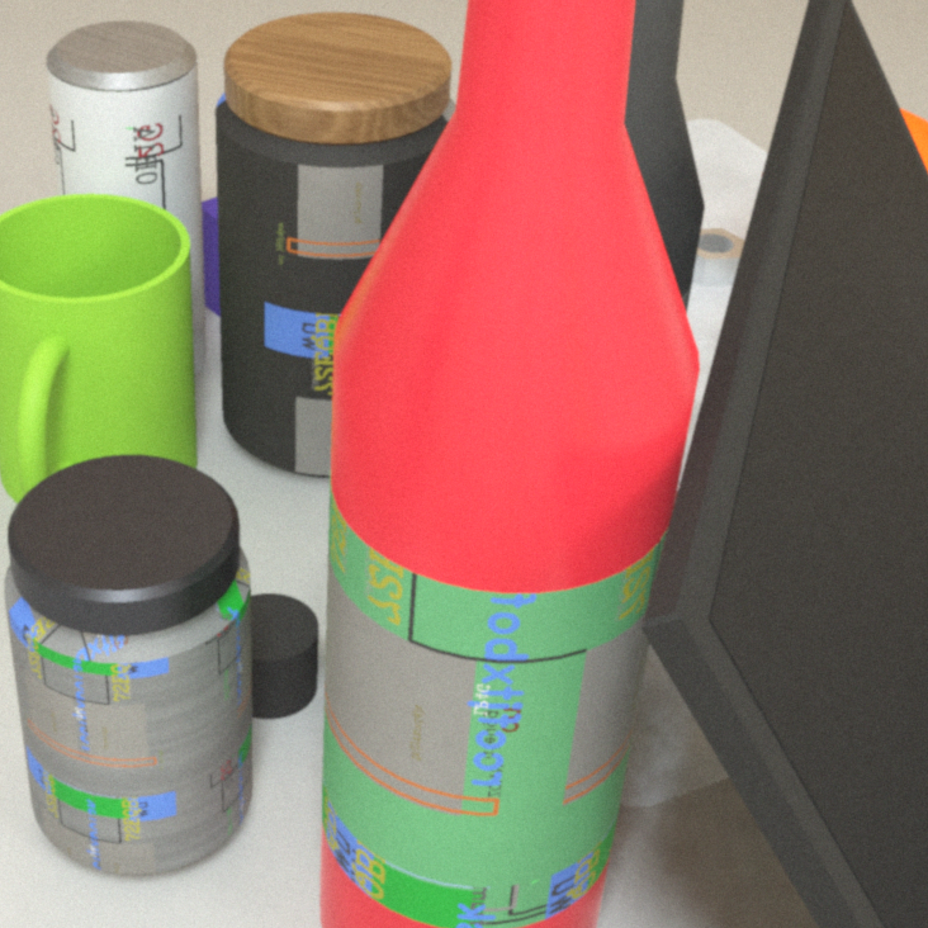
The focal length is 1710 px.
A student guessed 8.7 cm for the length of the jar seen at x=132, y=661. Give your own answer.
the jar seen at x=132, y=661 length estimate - 11.6 cm
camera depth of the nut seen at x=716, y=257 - 72.6 cm
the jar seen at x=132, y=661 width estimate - 6.1 cm
